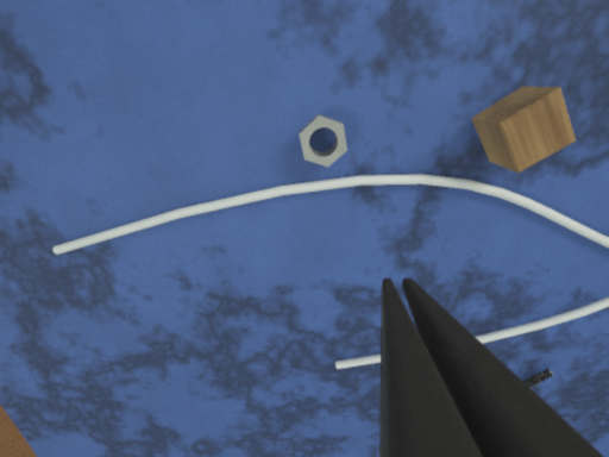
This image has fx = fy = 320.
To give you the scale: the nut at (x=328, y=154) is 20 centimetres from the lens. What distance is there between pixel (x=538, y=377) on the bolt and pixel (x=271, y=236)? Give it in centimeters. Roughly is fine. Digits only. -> 28
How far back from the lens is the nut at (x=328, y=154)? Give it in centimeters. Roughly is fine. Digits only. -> 20
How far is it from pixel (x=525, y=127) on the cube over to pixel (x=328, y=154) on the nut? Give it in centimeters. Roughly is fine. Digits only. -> 11
